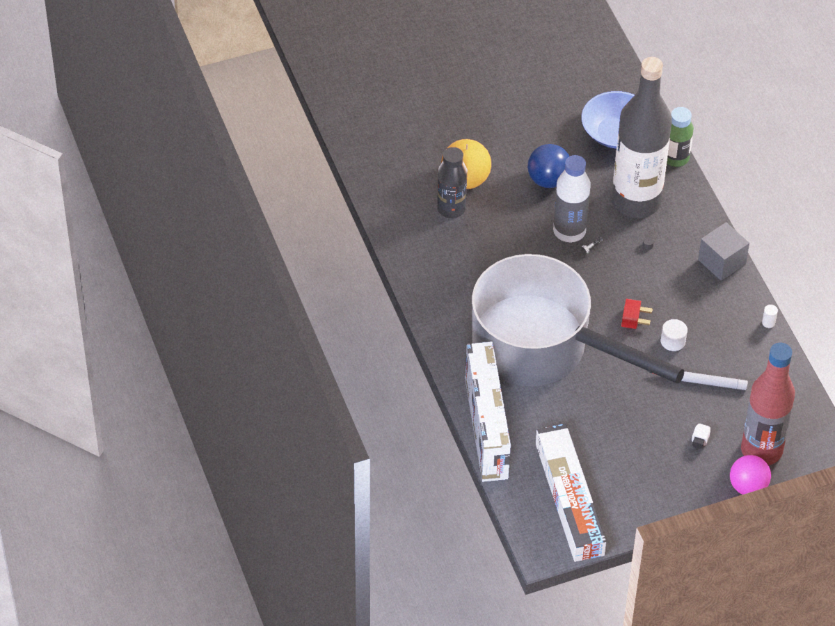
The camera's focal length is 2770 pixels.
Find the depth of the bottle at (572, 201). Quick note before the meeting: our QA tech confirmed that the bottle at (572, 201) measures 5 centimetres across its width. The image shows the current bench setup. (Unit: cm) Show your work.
Physical size = 5.0 cm (as stated)
Endpoints: (556, 197), (589, 200)
Apparent size = √((589 - 556)² + (200 - 197)²) = 33 px
Distance = focal length × physical size / apparent size = 2770 × 5.0 / 33 = 419.7 cm
